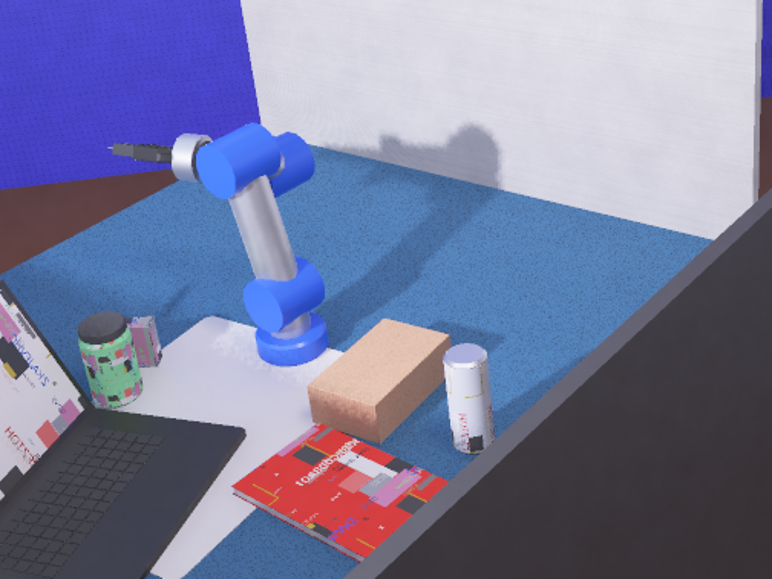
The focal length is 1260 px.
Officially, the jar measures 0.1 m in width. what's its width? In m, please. 0.1 m
